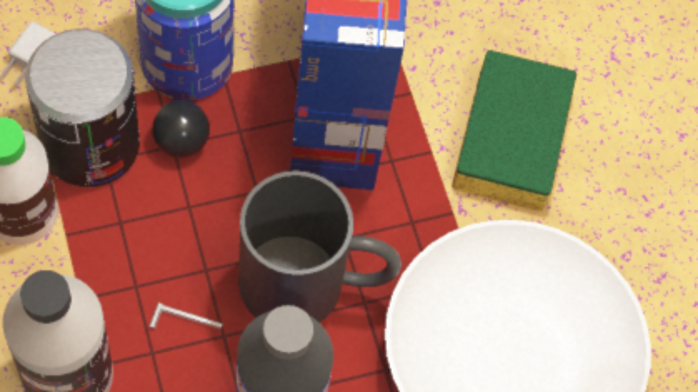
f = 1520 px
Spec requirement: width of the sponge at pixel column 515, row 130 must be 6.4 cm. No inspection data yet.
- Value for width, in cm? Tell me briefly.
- The sponge at pixel column 515, row 130: about 6.9 cm.
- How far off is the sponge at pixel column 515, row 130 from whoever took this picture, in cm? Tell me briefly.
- The depth is 110.3 cm.
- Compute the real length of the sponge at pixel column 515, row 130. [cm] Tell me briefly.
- Around 11.1 cm, longest side.
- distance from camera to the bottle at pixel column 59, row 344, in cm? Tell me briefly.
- 94 cm, roughly.
